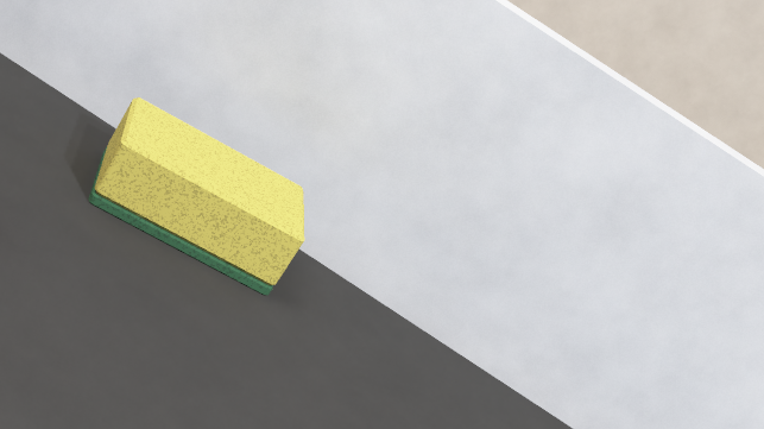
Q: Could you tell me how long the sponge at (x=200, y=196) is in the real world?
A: Approximately 108mm.
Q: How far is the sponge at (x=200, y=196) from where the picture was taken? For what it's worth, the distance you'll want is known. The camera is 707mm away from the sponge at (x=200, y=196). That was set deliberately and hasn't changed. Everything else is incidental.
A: 707mm.
